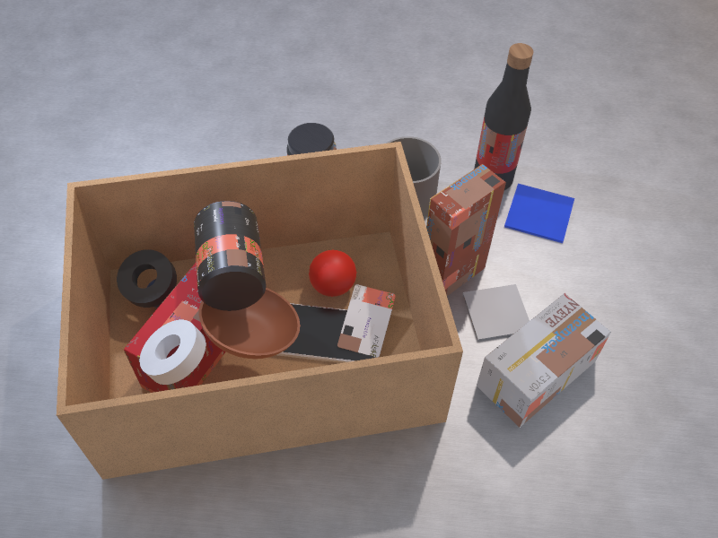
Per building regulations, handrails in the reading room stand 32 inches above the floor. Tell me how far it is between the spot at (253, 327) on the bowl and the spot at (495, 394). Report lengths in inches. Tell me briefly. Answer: Around 11.7 inches.
